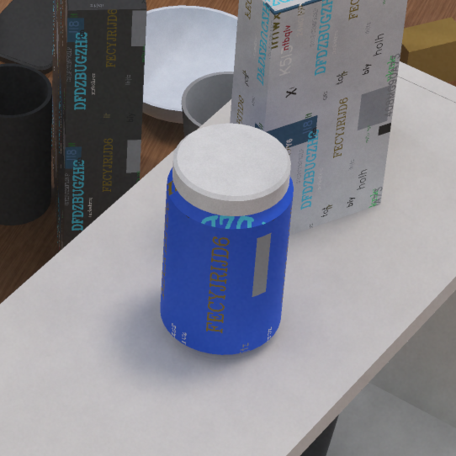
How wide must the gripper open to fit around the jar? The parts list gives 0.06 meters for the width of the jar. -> The jar measures 0.06 meters across.
